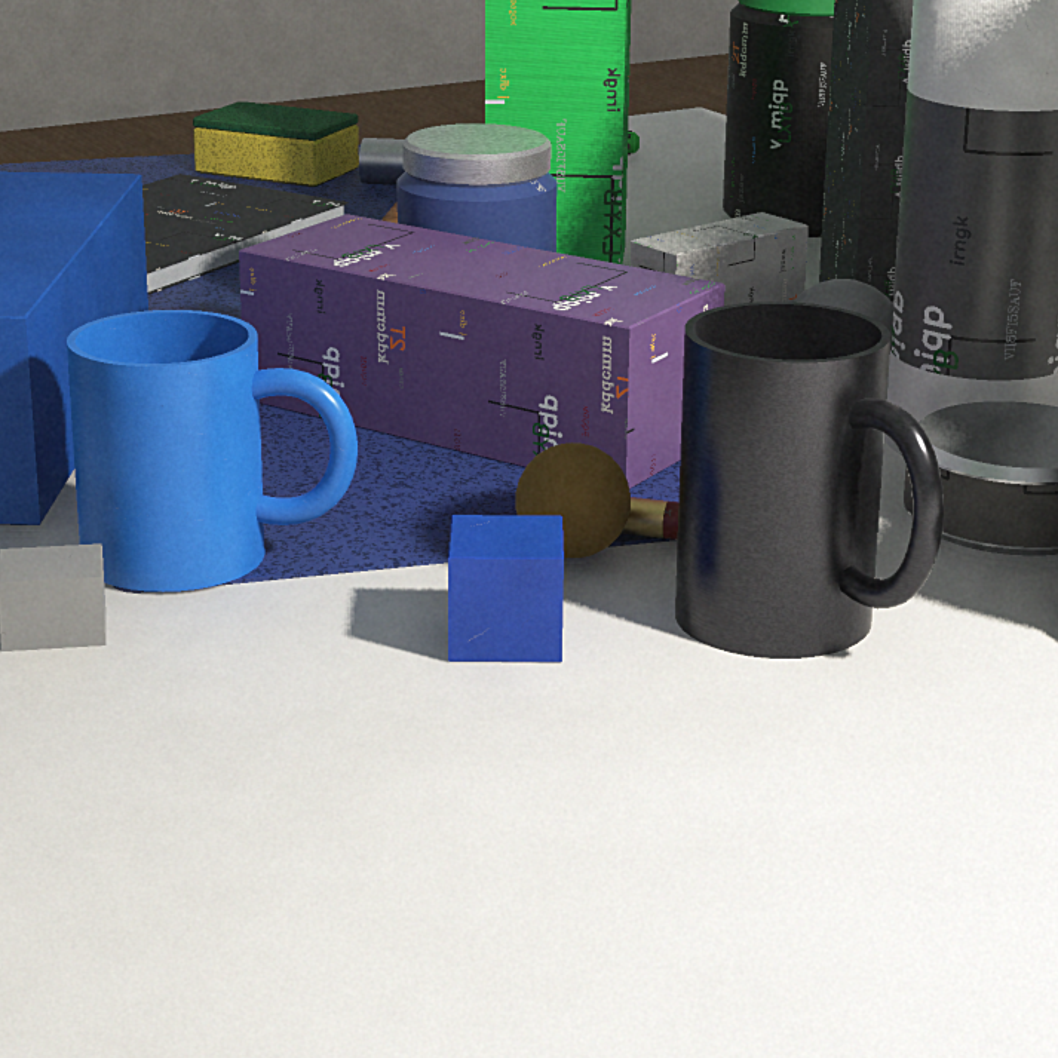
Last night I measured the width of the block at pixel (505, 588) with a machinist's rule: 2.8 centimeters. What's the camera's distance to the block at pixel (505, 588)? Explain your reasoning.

True size ≈ 2.8 cm (from the question)
Edge pixels: (448, 589), (563, 589)
Size in the image = 563 - 448 = 115 px
Focal length ≈ 2380 px
Distance from the camera = focal length × true size / size in the image = 2380 × 2.8 / 115 = 57.9 cm
